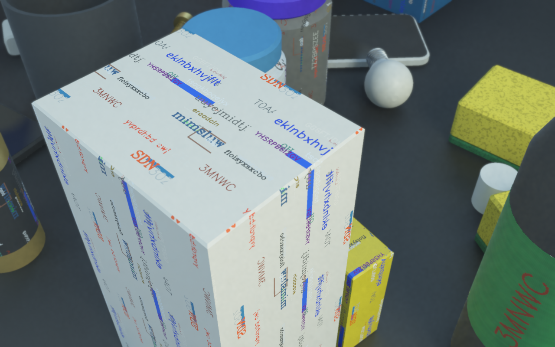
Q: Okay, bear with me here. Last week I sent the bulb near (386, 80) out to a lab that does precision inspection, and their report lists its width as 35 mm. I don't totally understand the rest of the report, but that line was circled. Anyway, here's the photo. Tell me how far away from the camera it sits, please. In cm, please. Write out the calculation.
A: Real span ≈ 3.5 cm (given)
Edges: (365, 78), (412, 78)
Span in the image = 412 - 365 = 47 px
Focal length ≈ 590 px
Depth = focal length * real span / span in the image = 590 * 3.5 / 47 = 43.9 cm
